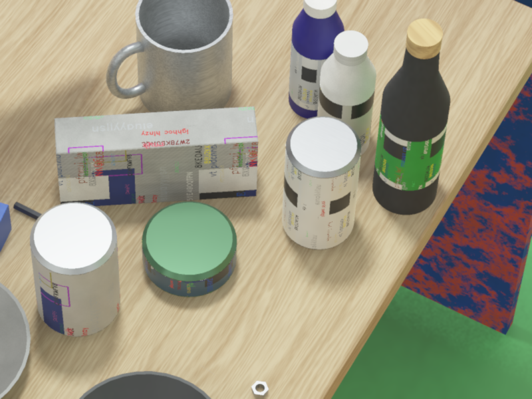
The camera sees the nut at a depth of 6.4 ft.
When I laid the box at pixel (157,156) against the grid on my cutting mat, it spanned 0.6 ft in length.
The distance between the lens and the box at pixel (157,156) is 6.7 ft.
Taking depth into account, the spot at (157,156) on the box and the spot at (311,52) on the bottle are 0.6 ft apart.
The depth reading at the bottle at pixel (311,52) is 6.8 ft.
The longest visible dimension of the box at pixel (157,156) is 0.6 ft.
